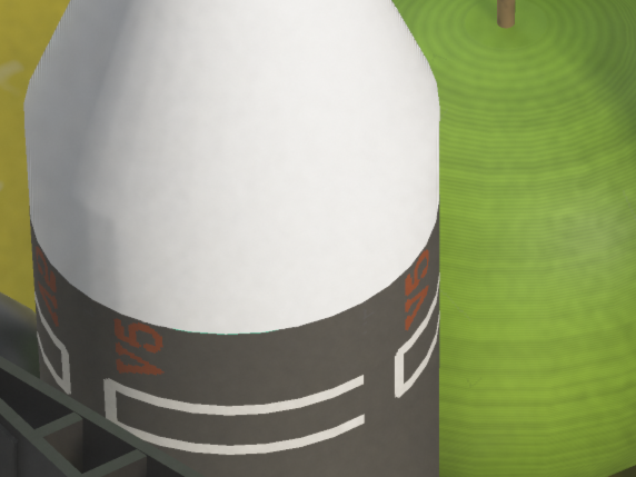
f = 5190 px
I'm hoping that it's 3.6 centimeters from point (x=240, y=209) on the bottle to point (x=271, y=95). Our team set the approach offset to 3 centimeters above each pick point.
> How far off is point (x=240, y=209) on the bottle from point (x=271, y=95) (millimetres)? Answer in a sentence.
I'd say 15 mm.
